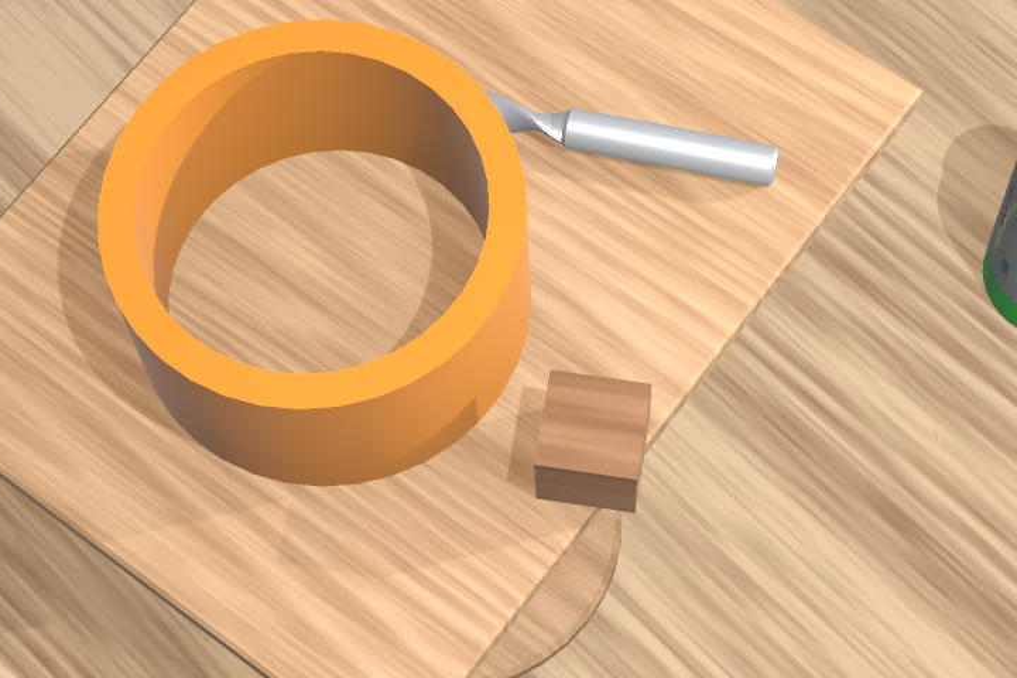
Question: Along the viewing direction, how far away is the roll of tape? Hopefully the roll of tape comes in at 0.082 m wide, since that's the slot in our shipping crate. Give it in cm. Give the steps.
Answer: True size ≈ 9.0 cm
Edges: (129, 332), (521, 169)
Apparent size = √((521 − 129)² + (332 − 169)²) = 425 px
Focal length ≈ 2570 px
Depth = focal length × true size / apparent size = 2570 × 9.0 / 425 = 54.4 cm
